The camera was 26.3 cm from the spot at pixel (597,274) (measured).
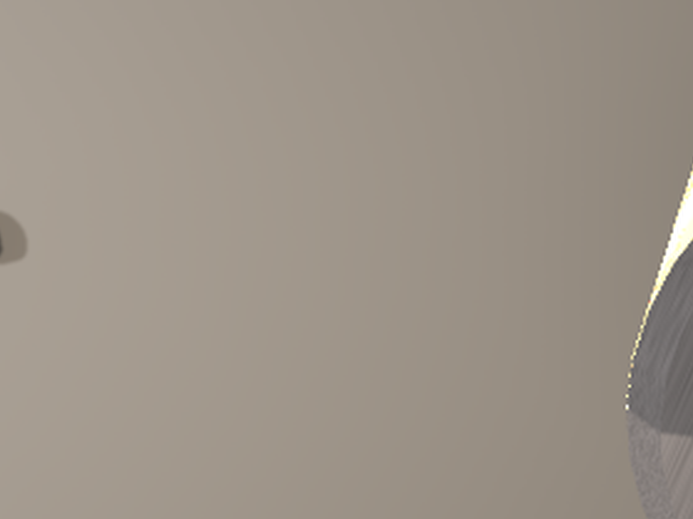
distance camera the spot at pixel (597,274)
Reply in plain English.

No need to estimate: it's 26.3 cm.

